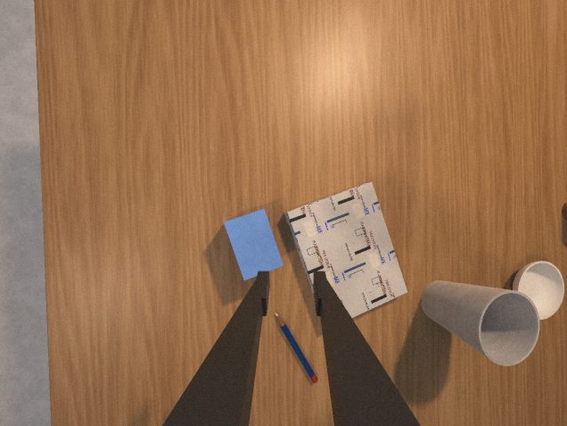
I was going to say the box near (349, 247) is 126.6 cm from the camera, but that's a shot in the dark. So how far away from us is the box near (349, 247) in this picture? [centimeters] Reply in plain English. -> The distance between the lens and the box near (349, 247) is 36.5 cm.
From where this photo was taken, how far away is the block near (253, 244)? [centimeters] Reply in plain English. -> The depth at the block near (253, 244) is 31.6 cm.
